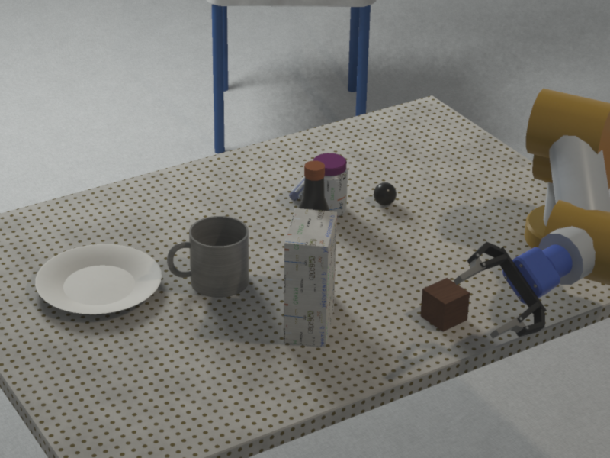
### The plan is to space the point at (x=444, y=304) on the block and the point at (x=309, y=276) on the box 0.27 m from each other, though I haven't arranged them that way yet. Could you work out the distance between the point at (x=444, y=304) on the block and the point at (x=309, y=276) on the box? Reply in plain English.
Straight line: 0.22 m.

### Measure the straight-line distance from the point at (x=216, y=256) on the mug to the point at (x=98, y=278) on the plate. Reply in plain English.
About 0.2 m apart.

